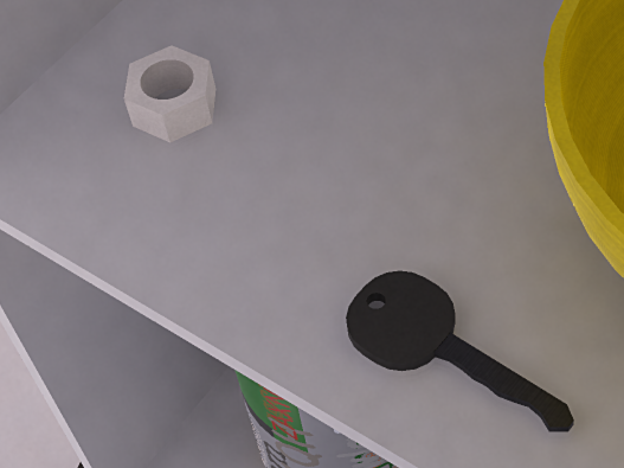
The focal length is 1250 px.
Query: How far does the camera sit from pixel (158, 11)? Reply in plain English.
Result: The camera is 0.325 m from pixel (158, 11).
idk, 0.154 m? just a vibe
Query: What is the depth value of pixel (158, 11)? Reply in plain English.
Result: 0.325 m.
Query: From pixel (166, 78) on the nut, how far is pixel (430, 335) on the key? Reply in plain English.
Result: Looks like 0.097 m.
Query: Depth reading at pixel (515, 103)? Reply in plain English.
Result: The depth is 0.295 m.
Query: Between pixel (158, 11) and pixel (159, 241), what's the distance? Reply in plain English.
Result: It's about 0.074 m.
